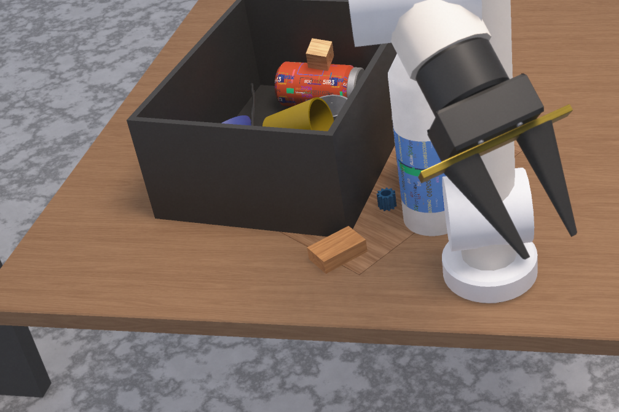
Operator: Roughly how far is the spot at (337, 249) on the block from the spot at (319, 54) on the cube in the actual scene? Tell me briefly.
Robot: Looks like 0.4 m.
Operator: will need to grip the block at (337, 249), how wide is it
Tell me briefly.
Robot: Just about 0.04 m.
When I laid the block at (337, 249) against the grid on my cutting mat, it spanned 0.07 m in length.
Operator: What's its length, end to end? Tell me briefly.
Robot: 0.07 m.
